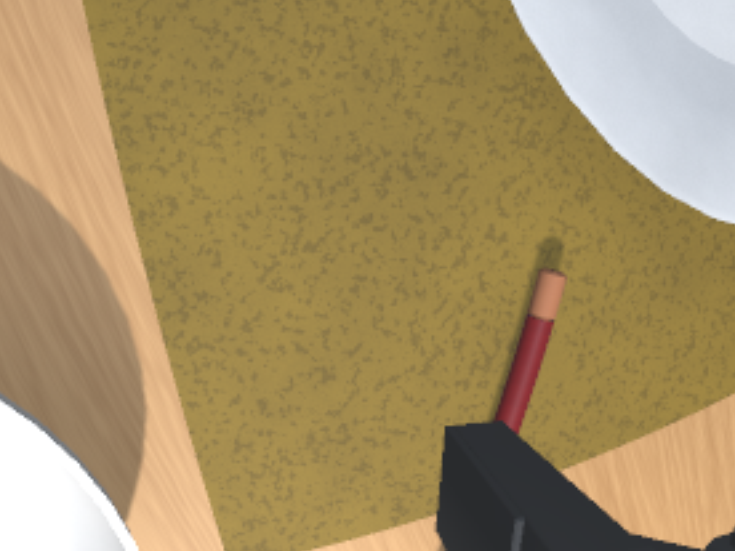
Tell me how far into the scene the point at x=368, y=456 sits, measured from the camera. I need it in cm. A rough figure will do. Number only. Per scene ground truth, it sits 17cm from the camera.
17
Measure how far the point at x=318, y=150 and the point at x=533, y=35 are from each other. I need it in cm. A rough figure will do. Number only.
5
